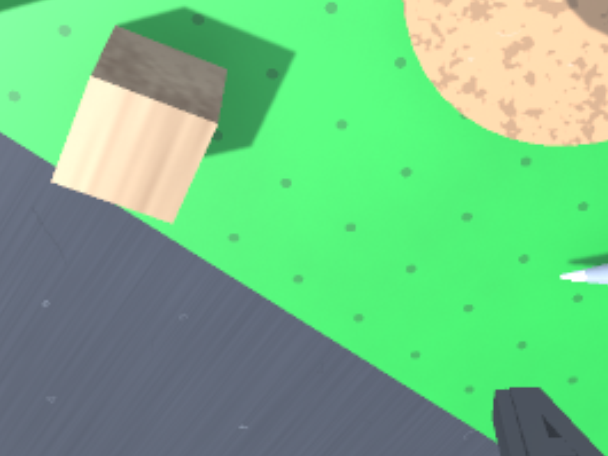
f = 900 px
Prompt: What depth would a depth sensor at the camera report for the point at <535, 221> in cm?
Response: Depth: 24.9 cm.

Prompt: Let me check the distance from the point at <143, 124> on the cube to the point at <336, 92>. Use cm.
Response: Estimated: 5.3 cm.

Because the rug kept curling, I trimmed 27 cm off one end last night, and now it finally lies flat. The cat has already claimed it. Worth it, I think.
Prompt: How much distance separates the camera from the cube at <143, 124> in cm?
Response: I'd say 19.9 cm.

